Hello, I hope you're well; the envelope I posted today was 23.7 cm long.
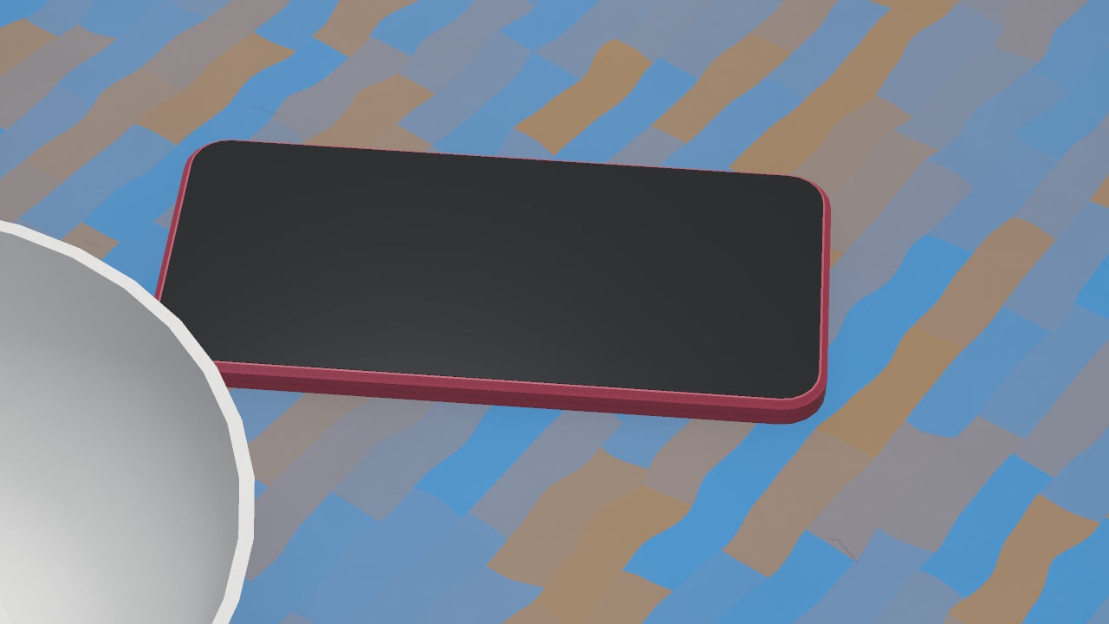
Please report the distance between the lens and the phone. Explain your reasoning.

Physical size ≈ 15.4 cm
Opposite edges: (162, 260), (828, 302)
Size in pixels = √((828 − 162)² + (302 − 260)²) = 667 px
Focal length ≈ 3010 px
Depth = focal length × physical size ÷ size in pixels = 3010 × 15.4 ÷ 667 = 69.5 cm
